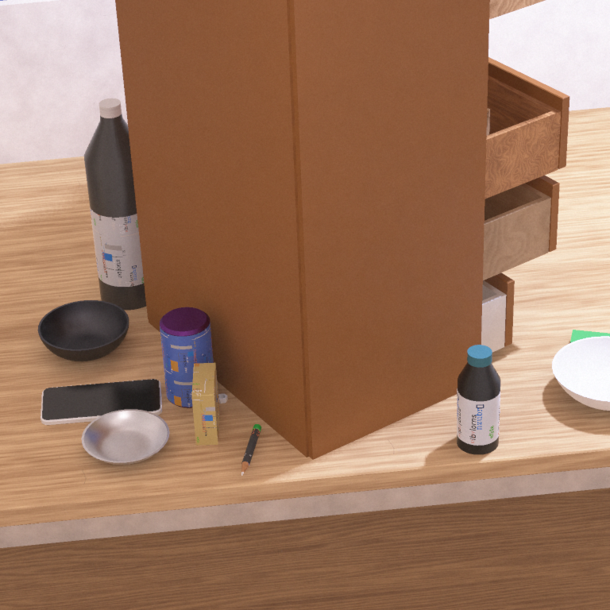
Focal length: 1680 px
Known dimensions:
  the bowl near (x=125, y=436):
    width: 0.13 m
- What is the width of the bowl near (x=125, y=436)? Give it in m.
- 0.13 m
